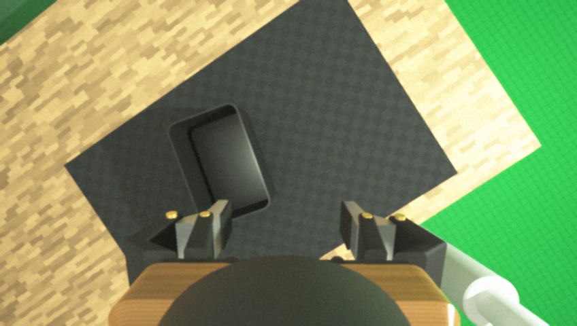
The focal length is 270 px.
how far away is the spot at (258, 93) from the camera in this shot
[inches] 18 inches
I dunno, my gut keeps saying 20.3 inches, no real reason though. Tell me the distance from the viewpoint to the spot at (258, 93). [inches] 18 inches
